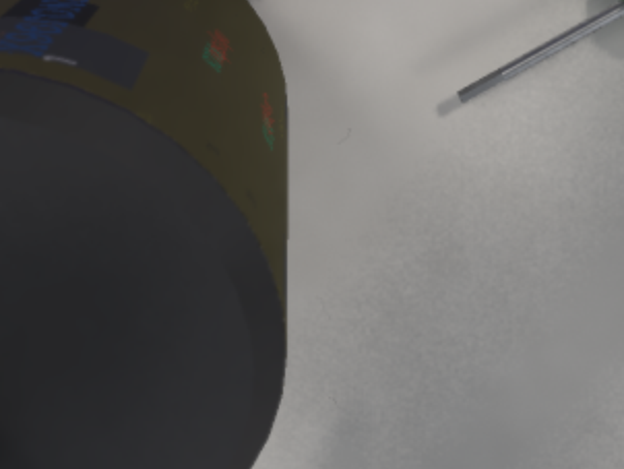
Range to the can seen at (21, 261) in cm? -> 11.6 cm
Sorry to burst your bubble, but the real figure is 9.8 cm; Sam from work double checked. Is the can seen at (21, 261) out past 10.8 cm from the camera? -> no
